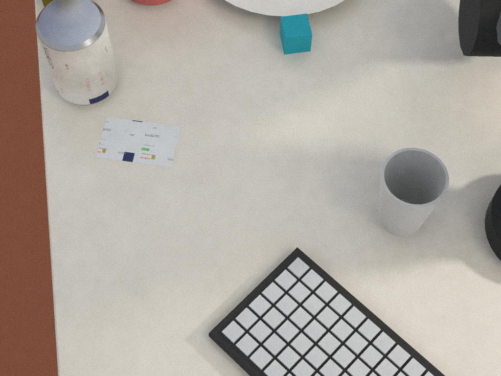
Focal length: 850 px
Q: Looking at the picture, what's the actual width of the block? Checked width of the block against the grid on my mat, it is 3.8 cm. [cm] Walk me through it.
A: Actual size ≈ 3.8 cm (given)
Answer: 3.8 cm
